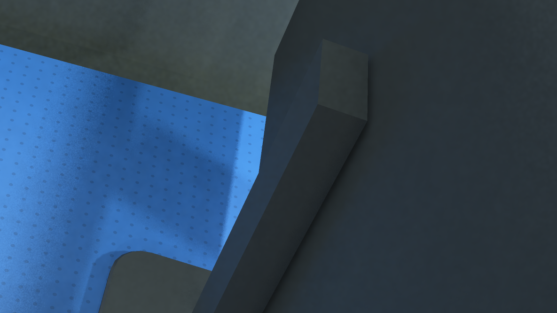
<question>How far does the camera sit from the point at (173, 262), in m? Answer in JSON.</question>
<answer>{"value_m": 0.749}</answer>
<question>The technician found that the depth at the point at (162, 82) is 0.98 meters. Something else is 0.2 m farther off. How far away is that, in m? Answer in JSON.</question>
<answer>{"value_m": 1.18}</answer>
